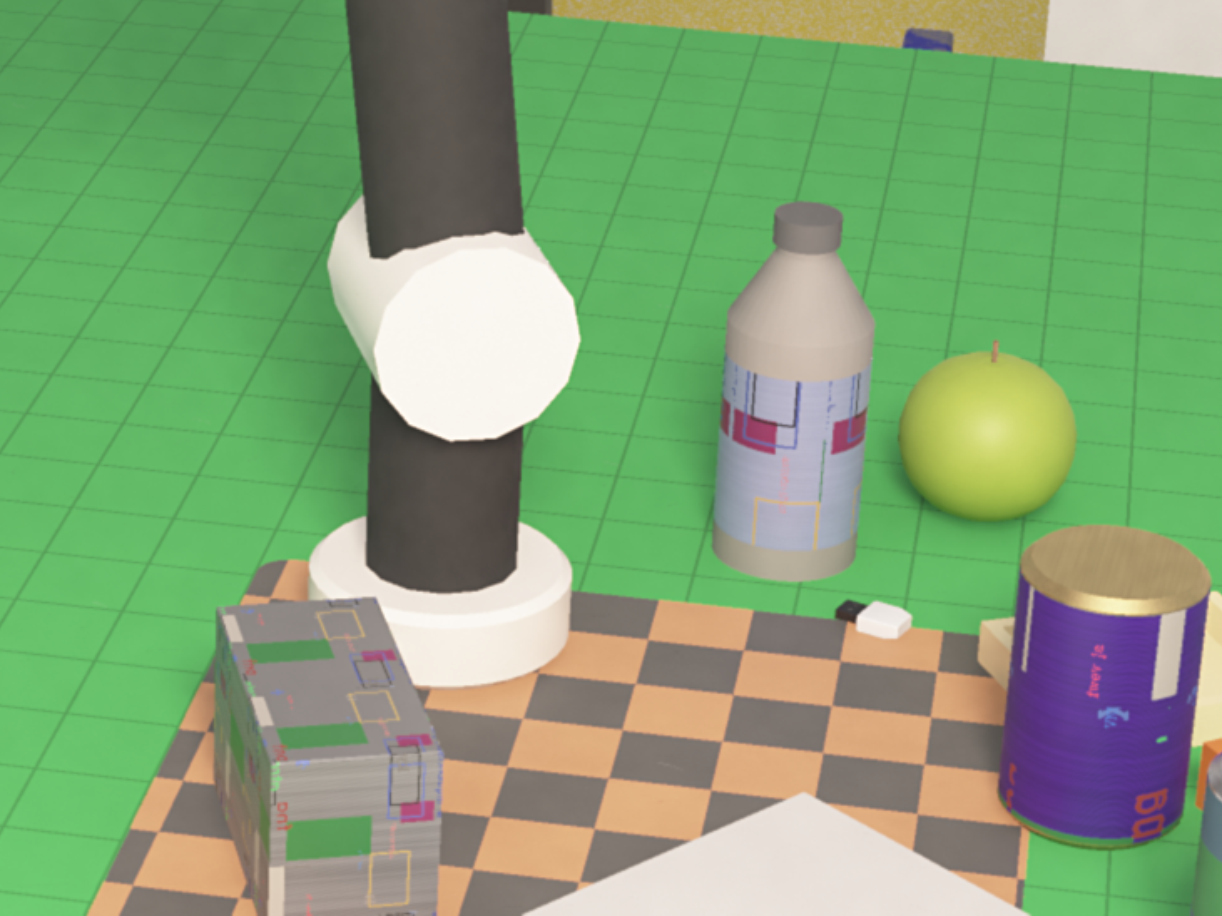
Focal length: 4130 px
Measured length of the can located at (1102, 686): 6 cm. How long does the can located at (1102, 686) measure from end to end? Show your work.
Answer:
Actual size = 6.0 cm (from the question)
There's nothing to calculate: the length is 6.0 cm.
